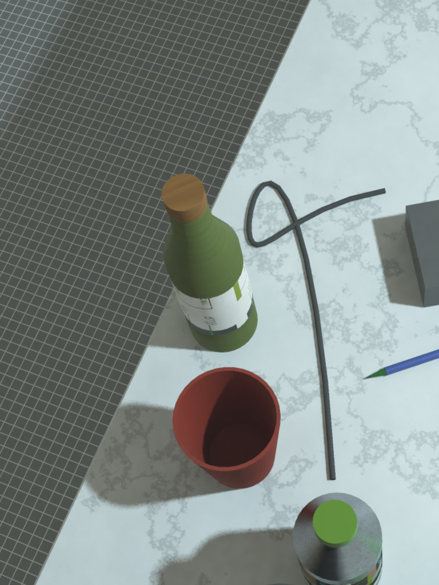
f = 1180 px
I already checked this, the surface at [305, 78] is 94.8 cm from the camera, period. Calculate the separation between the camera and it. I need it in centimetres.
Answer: 94.8cm
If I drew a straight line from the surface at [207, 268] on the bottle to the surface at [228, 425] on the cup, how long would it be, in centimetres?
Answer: ~14.1cm
